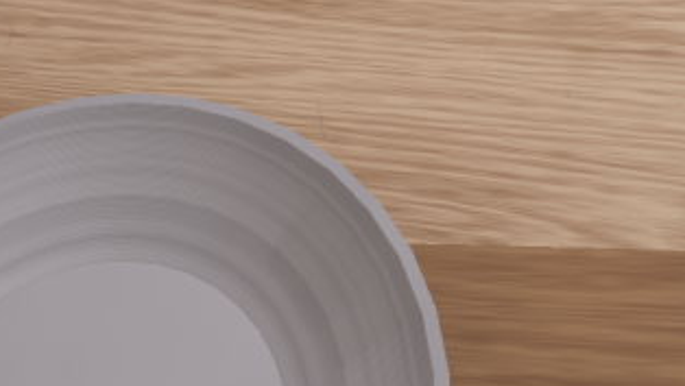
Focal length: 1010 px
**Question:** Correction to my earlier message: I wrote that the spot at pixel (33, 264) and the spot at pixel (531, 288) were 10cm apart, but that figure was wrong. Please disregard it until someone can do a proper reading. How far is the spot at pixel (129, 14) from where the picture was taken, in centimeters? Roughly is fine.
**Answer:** approx. 31cm

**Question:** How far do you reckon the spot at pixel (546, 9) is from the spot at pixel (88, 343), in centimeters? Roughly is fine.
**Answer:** approx. 15cm

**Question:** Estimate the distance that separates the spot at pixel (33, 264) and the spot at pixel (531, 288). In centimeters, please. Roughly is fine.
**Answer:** approx. 13cm

